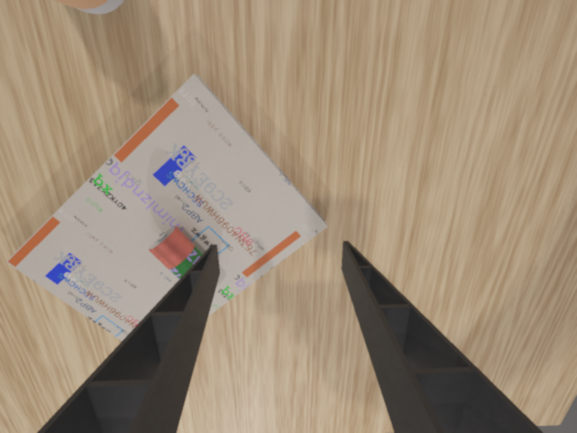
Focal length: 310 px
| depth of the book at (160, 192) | 23 centimetres |
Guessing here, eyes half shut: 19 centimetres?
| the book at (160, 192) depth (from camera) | 23 centimetres |
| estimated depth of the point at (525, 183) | 26 centimetres |
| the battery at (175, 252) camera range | 22 centimetres |
